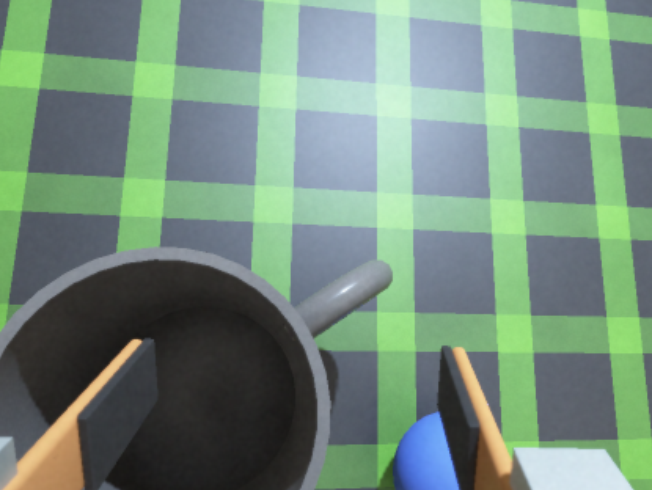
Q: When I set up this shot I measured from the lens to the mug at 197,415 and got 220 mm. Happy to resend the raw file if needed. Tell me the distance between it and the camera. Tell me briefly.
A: The scene depth at the mug at 197,415 is 220 mm.
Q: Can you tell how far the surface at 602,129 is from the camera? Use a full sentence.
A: The distance from the camera to the surface at 602,129 is 273 mm.
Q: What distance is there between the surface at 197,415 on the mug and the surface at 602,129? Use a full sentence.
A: A string stretched from the surface at 197,415 on the mug to the surface at 602,129 would measure 230 mm.
